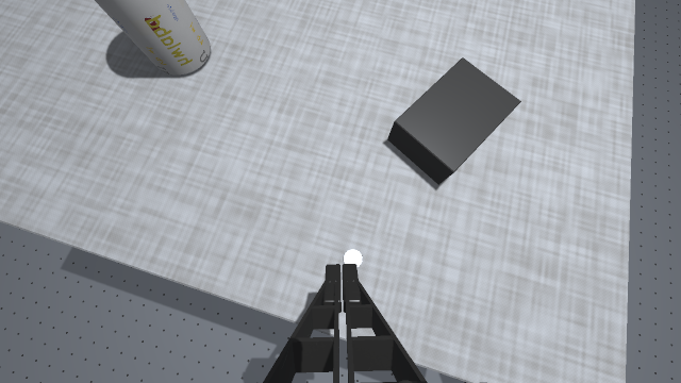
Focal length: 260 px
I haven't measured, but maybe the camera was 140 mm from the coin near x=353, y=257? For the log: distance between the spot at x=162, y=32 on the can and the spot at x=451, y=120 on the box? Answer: About 282 mm
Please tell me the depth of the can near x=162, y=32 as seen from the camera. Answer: About 246 mm
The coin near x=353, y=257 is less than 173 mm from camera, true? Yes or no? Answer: No
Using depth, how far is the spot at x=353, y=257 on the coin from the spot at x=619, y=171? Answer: About 289 mm
